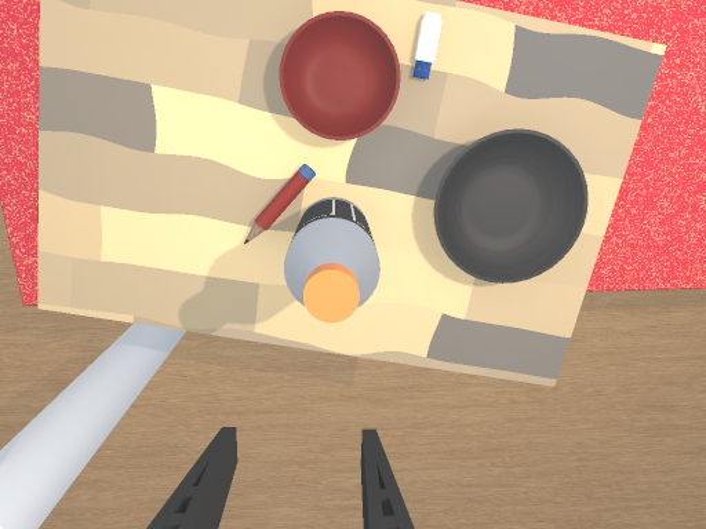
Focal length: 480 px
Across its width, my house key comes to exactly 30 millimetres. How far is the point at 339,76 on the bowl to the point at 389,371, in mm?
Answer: Roughly 887 millimetres.
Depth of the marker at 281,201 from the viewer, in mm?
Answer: It's roughly 391 millimetres from the lens.
